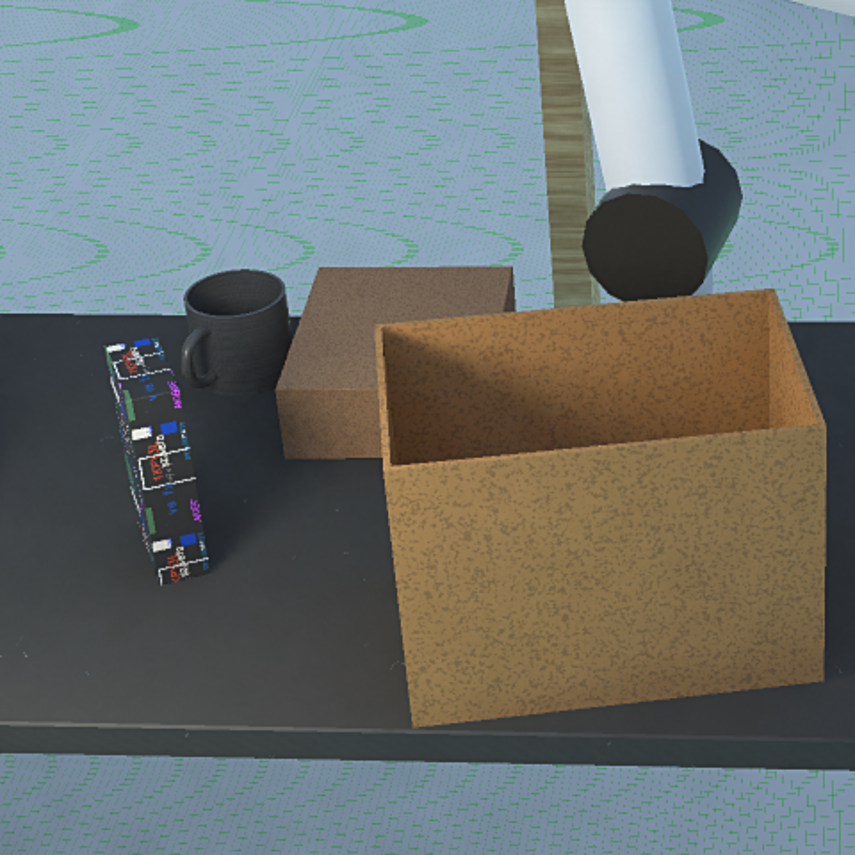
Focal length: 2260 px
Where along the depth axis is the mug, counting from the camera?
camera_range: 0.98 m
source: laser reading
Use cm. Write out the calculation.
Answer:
Depth ≈ 98.0 cm (given)
No estimate is needed, so the answer is 98.0 cm.
